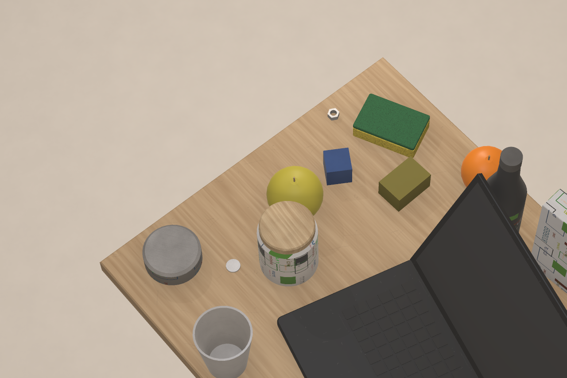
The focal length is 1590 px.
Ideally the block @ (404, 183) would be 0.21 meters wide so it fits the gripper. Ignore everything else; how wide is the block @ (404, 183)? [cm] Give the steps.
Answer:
Depth ≈ 234.2 cm
Edges: (385, 199), (423, 168)
Apparent size = √((423 − 385)² + (199 − 168)²) = 49 px
Actual size = depth × apparent size / focal length = 234.2 × 49 / 1590 = 7.2 cm
